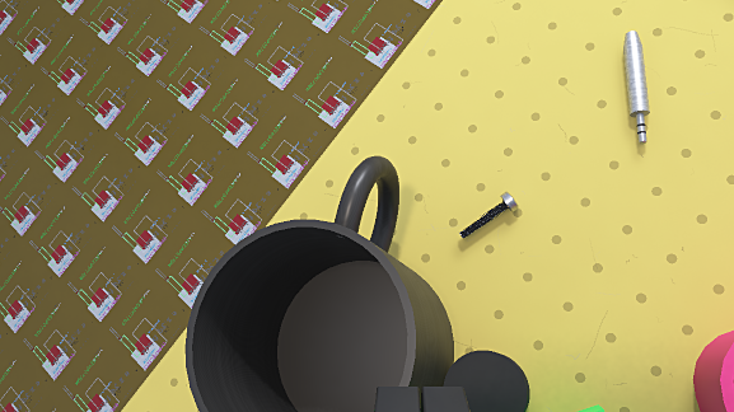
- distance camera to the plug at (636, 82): 28.8 centimetres.
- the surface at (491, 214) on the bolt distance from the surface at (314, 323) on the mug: 9.9 centimetres.
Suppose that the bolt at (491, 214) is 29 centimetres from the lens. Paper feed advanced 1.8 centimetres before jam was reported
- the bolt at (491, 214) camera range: 29 centimetres.
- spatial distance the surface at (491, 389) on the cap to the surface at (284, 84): 113.8 centimetres.
